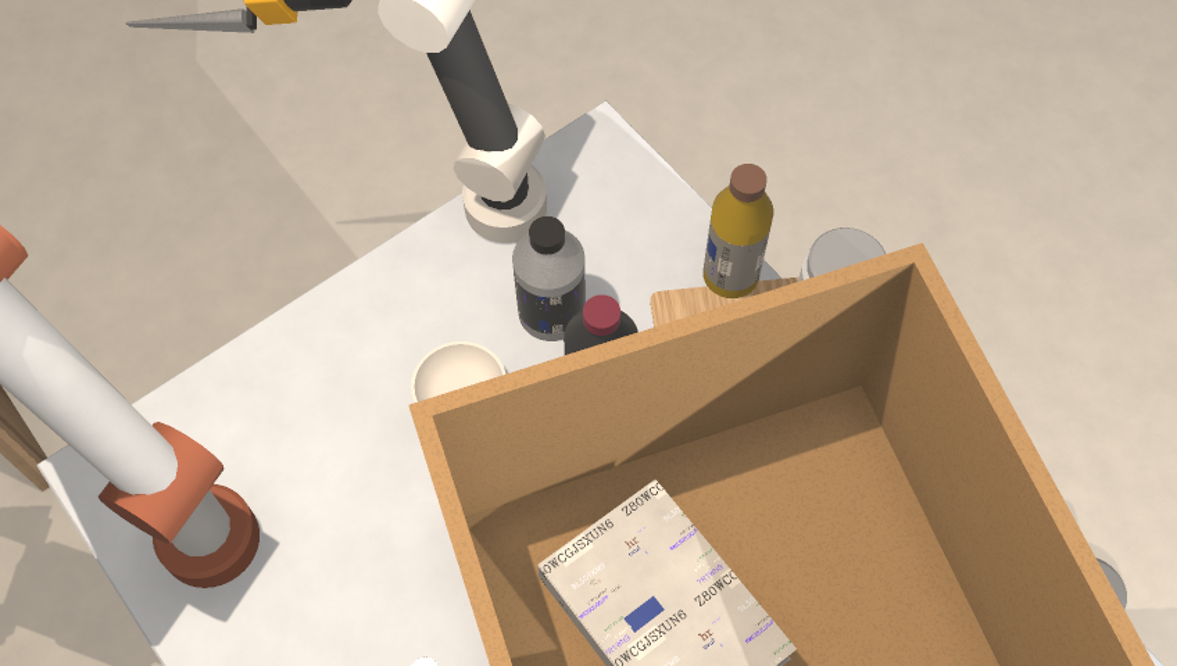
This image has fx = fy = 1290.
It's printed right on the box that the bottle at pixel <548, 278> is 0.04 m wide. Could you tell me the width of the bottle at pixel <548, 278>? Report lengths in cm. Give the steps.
Real size ≈ 4.0 cm (from the question)
So the width is 4.0 cm.
